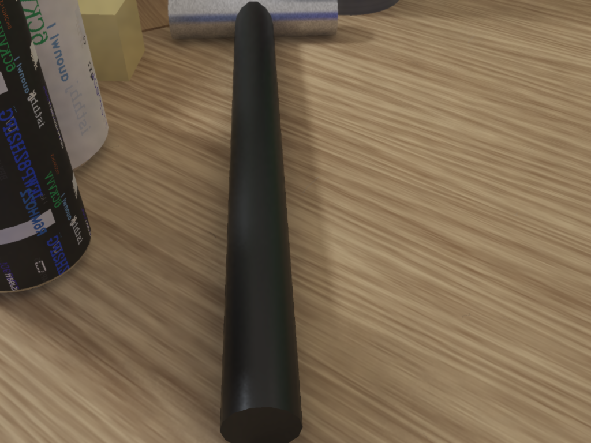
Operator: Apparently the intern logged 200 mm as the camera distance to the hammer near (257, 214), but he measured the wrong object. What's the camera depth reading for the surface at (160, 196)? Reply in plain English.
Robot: About 283 mm.
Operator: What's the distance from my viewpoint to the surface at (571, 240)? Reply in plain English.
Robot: 261 mm, roughly.
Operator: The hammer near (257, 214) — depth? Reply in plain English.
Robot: Roughly 235 mm from the viewpoint.
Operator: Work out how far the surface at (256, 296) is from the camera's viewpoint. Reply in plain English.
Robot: That's 204 mm.
